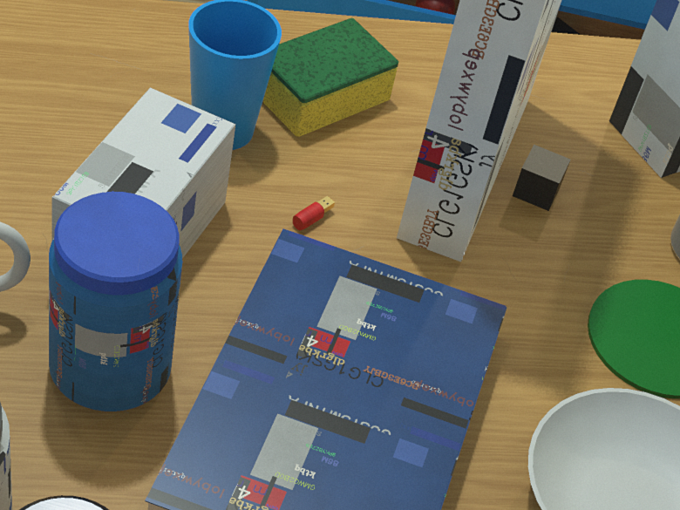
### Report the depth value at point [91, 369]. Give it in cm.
~84.5cm.

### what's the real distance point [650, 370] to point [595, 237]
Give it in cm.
~12.8cm.

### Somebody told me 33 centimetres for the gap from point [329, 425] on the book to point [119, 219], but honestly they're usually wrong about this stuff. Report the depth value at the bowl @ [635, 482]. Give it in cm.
~90.2cm.

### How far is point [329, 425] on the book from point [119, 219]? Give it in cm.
~17.9cm.

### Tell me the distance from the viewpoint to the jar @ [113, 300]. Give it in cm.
~80.1cm.

